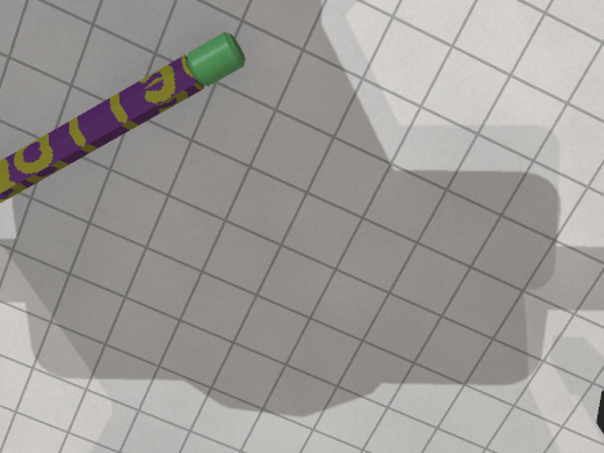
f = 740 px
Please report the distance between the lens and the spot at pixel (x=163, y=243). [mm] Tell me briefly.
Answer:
Looks like 175 mm.
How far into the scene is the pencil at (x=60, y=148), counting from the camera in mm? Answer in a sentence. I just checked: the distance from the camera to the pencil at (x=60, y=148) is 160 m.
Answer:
It looks closer to 160 mm, so I'd double-check that 160 m.
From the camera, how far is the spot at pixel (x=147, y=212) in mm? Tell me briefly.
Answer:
Maybe 173 mm.
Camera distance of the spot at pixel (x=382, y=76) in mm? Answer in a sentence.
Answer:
It's 161 mm away.
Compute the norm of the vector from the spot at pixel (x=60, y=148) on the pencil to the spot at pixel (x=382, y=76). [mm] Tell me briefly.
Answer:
Straight line: 72 mm.
